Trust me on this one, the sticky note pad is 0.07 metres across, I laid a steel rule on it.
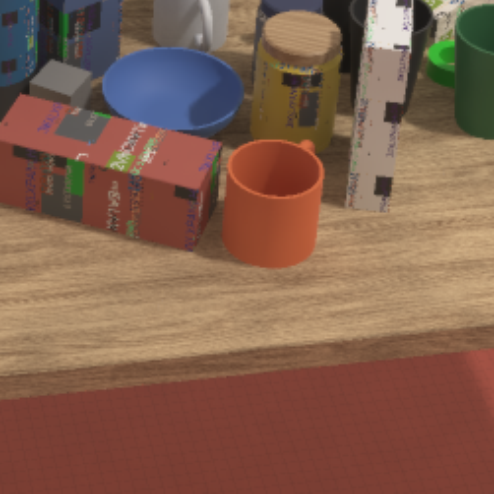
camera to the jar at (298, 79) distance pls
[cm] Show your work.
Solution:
True span ≈ 7.1 cm
Edge pixels: (256, 75), (336, 85)
Apparent span = sqrt((336 - 256)^2 + (85 - 75)^2) = 81 px
Focal length ≈ 2190 px
Distance = focal length * true span / apparent span = 2190 * 7.1 / 81 = 192.0 cm
